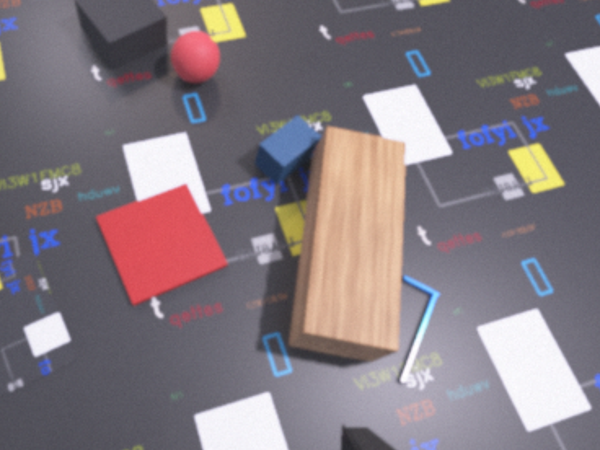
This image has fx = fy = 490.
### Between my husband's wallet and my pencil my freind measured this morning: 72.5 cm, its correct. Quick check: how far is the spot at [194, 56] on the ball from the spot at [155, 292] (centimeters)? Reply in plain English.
Straight-line distance, the spot at [194, 56] on the ball to the spot at [155, 292]: 18.8 cm.

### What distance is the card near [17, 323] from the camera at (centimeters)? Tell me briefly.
The card near [17, 323] is at a depth of 29.7 cm.

